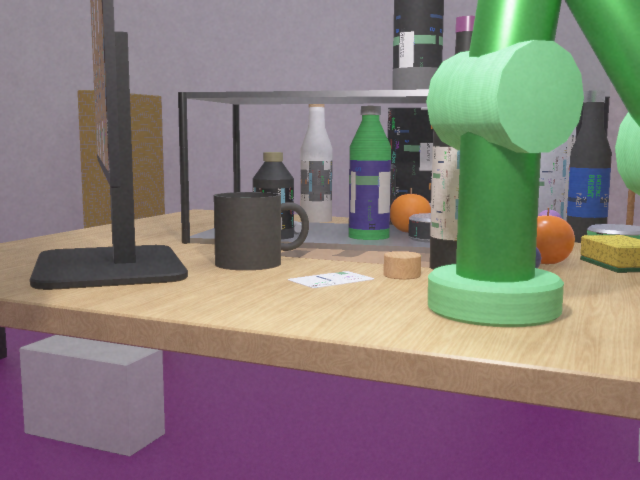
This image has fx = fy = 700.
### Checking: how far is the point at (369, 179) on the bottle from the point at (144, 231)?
Close to 16.1 in.

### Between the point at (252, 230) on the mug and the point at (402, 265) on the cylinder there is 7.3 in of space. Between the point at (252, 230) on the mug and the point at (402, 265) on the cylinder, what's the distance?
I get 7.3 in.

